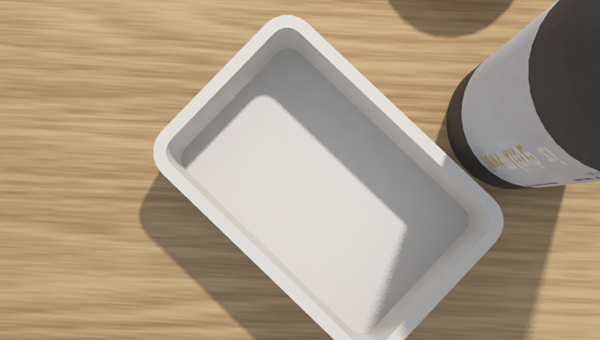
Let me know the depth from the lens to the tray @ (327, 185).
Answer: 41.2 centimeters, roughly.
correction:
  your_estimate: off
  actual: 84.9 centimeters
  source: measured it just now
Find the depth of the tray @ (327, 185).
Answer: That's 84.9 centimeters.
